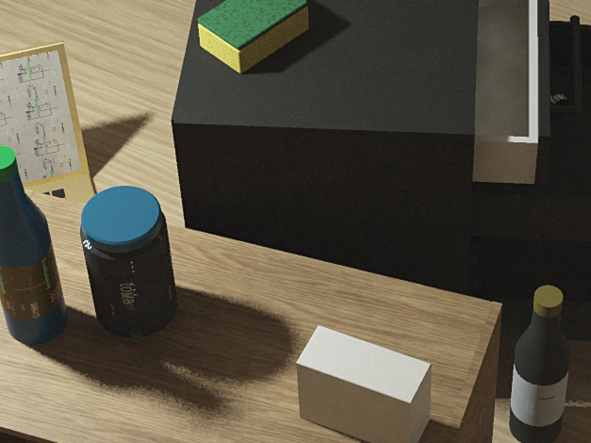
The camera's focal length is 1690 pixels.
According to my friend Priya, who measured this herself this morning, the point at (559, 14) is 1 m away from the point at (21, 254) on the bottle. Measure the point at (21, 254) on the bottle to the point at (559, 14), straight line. Straight line: 1 m.
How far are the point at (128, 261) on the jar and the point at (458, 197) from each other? It comes to 0.32 m.
